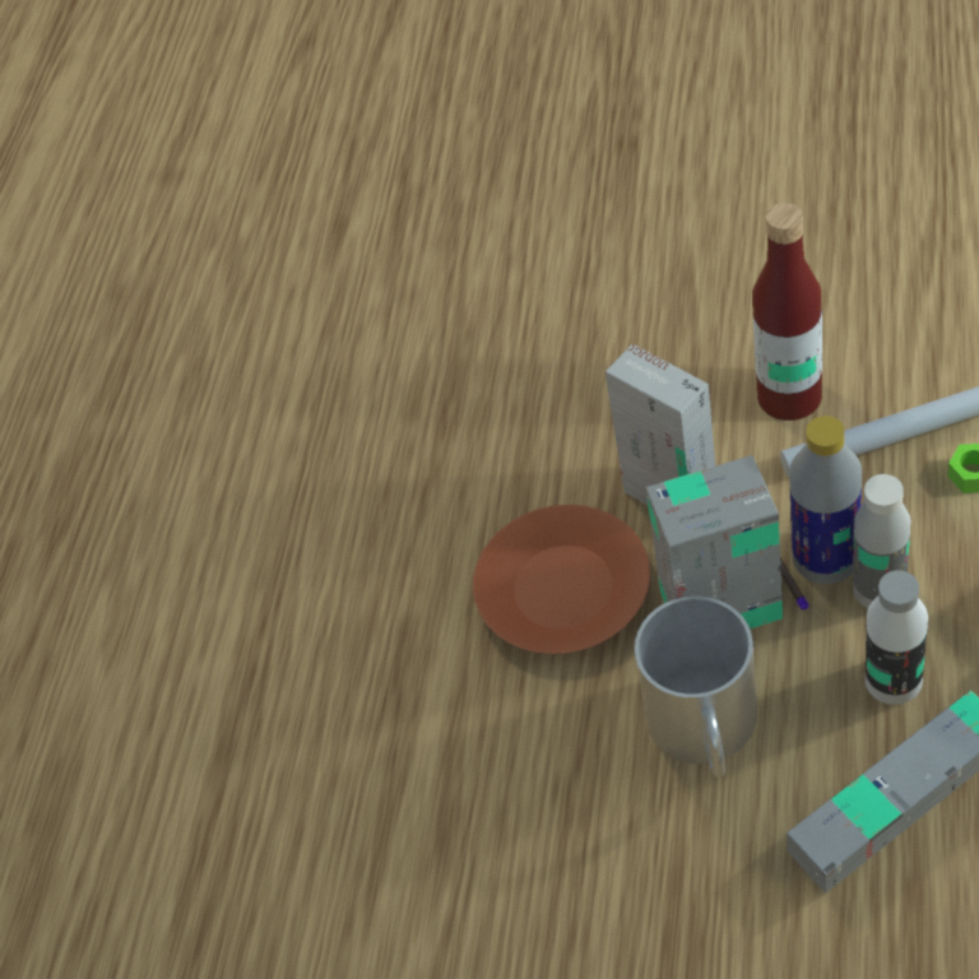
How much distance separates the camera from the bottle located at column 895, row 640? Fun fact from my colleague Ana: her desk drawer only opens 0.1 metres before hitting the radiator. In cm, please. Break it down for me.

True span ≈ 4.6 cm
Endpoints: (865, 635), (925, 639)
Apparent span = √((925 − 865)² + (639 − 635)²) = 60 px
Focal length ≈ 1730 px
Depth = focal length × true span ÷ apparent span = 1730 × 4.6 ÷ 60 = 132.6 cm
